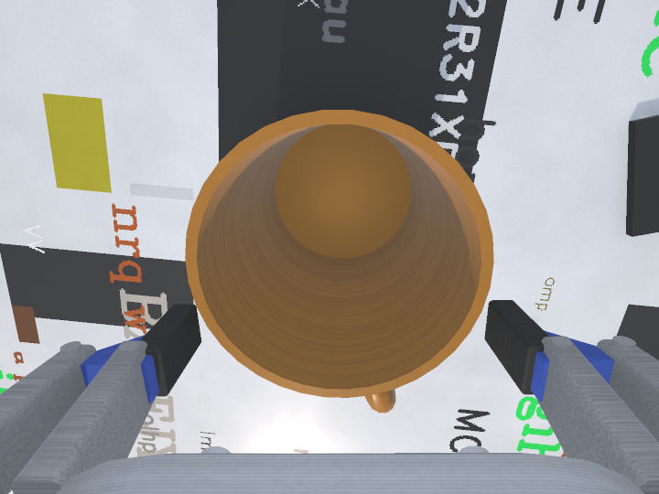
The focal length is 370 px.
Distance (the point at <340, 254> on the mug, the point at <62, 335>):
18.7 cm
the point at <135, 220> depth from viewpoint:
21 cm
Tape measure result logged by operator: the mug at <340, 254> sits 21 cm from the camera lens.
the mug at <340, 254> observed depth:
21 cm
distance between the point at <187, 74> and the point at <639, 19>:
21.6 cm
